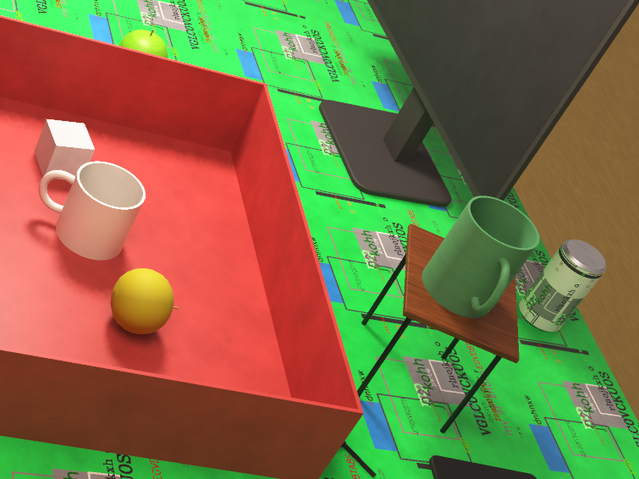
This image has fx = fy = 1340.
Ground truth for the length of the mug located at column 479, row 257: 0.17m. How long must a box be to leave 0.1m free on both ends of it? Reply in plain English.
That would be 0.37m.

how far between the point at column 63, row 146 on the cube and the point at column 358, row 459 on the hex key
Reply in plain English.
The direct distance between the point at column 63, row 146 on the cube and the point at column 358, row 459 on the hex key works out to 0.64m.

